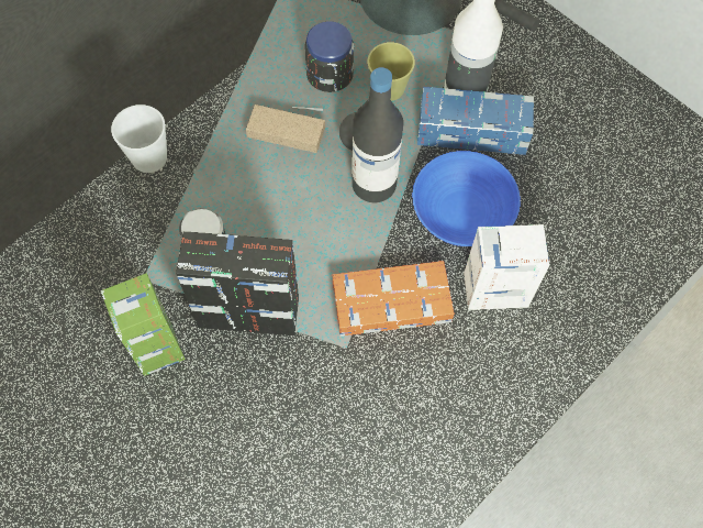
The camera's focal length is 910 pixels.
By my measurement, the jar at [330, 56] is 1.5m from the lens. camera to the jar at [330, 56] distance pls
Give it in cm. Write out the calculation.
Depth = 150.0 cm (your figure)
There's nothing to calculate: the depth is 150.0 cm.
